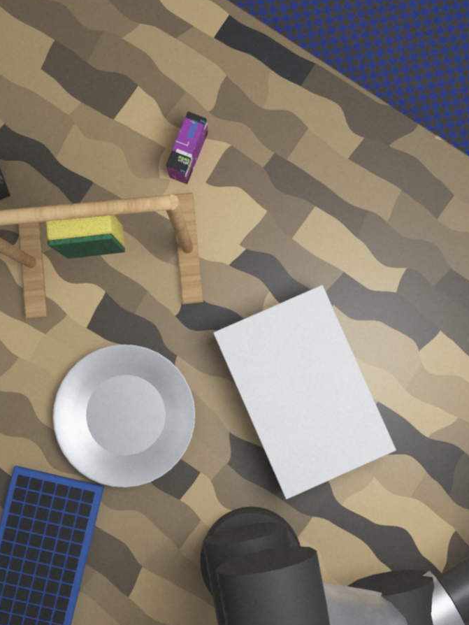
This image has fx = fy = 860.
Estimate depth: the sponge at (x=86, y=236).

923 mm

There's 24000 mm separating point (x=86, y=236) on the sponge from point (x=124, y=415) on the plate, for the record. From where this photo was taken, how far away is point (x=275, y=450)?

1153 mm

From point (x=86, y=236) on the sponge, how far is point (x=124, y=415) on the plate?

Roughly 389 mm. The 24000 mm figure must have the wrong number or unit.

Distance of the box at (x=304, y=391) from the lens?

1158 mm

